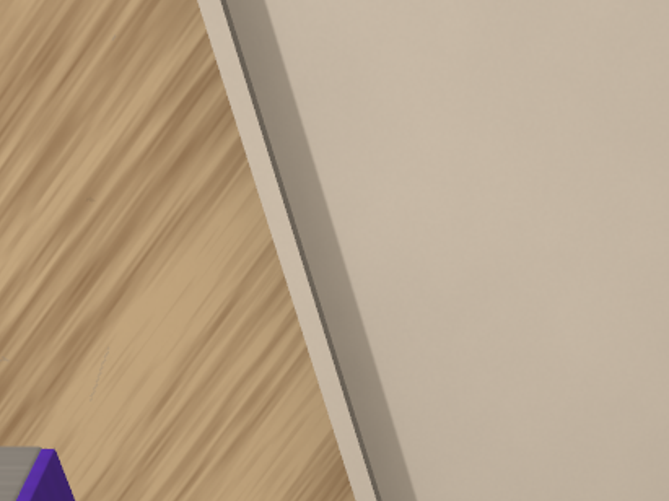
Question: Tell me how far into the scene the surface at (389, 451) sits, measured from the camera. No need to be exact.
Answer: It's about 16 cm away.

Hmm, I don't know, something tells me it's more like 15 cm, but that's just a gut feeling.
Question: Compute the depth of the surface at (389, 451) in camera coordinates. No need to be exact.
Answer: The surface at (389, 451) sits about 16 cm away.

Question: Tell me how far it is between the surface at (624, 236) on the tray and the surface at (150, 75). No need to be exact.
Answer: Around 9 cm.

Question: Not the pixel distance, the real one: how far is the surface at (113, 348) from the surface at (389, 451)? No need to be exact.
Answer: I'd say 5 cm.

